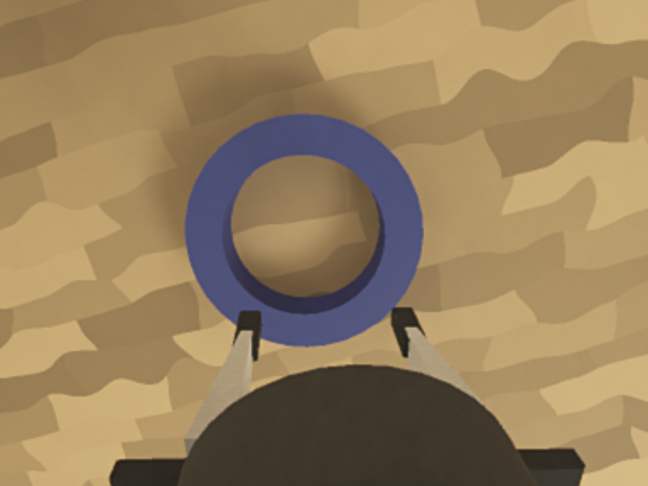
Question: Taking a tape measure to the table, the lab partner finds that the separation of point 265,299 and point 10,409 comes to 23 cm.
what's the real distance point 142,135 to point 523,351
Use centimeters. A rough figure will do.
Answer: around 30 cm

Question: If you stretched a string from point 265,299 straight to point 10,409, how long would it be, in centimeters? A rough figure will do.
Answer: 23 cm

